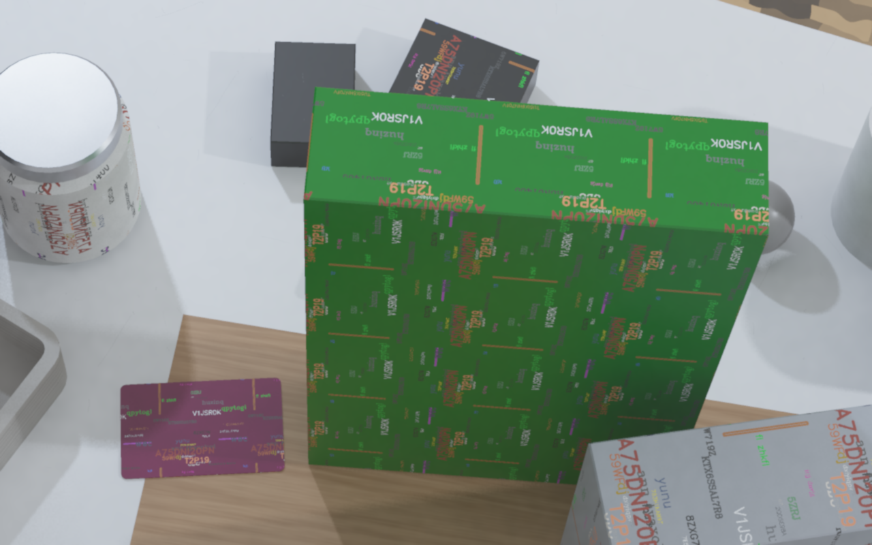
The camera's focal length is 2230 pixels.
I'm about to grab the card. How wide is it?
About 2.1 inches.

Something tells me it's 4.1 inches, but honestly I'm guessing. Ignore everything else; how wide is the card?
About 2.1 inches.

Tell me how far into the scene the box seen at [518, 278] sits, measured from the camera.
About 38 inches.

